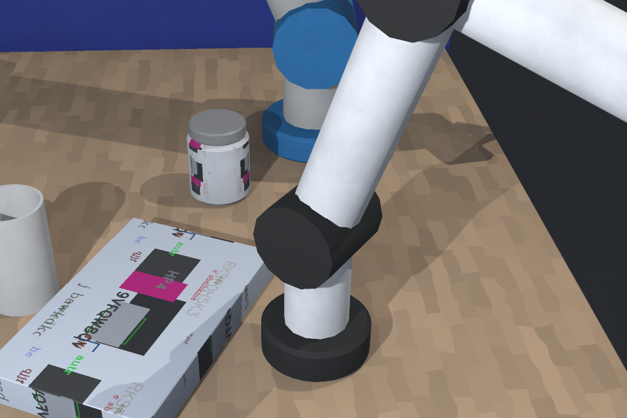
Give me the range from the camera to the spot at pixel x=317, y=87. 1.034 metres from the camera.
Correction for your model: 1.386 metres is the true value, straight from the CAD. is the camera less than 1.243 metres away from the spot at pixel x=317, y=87 No.
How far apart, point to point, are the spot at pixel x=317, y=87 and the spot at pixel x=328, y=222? Straight line: 0.521 metres.
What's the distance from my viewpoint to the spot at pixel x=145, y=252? 1.154 metres.
